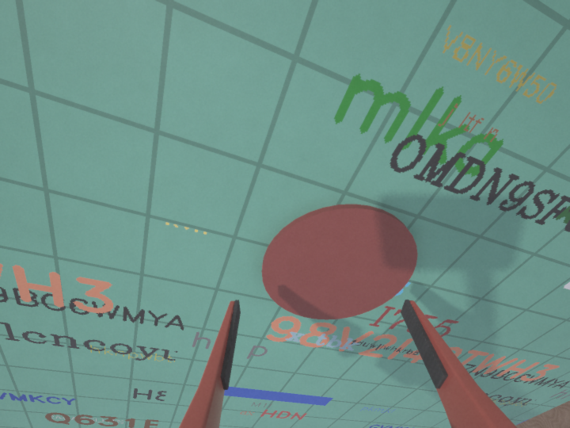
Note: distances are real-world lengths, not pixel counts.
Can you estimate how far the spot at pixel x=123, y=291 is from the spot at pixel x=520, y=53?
They're about 8.8 inches apart.

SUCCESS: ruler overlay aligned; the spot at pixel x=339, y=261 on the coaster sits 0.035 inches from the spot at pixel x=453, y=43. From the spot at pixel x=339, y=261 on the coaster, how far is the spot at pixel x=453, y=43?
0.035 inches can't be right. It looks like about 4.3 inches.

